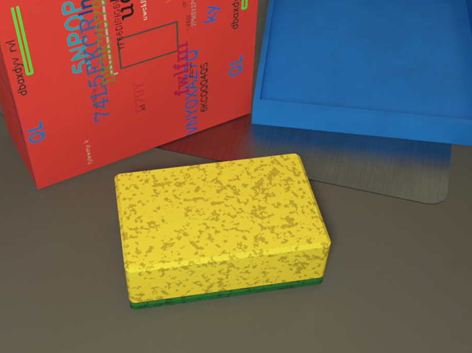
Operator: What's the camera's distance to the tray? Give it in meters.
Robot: 0.54 meters.
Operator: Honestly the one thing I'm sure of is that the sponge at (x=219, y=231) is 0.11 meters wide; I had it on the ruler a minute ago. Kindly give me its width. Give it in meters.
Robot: 0.11 meters.
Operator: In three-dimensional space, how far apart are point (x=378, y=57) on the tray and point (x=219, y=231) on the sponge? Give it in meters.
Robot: 0.24 meters.
